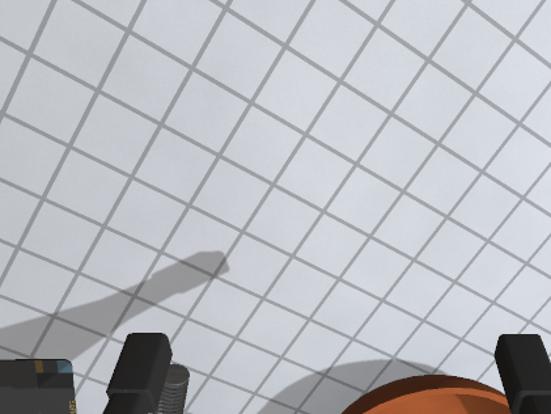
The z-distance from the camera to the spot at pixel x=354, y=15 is 0.17 m.
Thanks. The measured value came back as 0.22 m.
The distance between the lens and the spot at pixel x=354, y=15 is 0.22 m.
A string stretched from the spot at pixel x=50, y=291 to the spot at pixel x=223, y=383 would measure 0.1 m.
